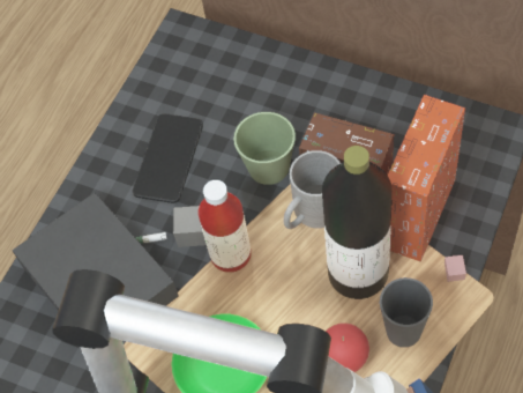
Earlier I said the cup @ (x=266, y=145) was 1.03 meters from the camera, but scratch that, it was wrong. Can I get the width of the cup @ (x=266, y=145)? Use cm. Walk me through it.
Depth: about 154.6 cm
Edge pixels: (237, 148), (292, 148)
Apparent span = 292 - 237 = 55 px
Focal length: about 1030 px
True span = depth * apparent span / focal length = 154.6 * 55 / 1030 = 8.3 cm
